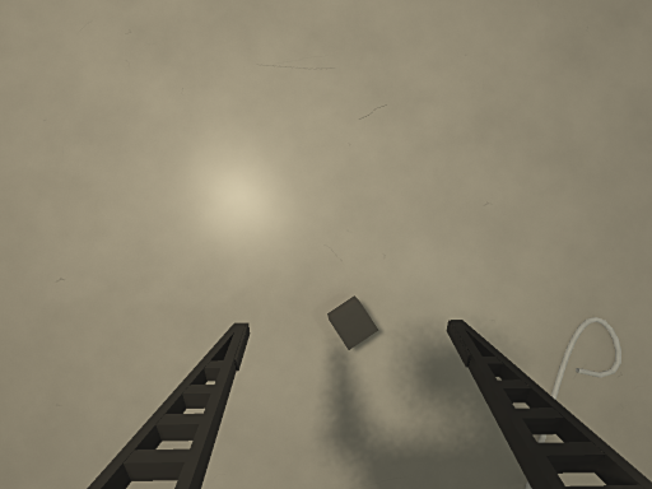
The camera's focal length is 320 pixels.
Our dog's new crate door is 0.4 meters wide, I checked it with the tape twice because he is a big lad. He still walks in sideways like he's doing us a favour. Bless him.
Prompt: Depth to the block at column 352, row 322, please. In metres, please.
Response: 0.258

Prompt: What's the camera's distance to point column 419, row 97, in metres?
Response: 0.298

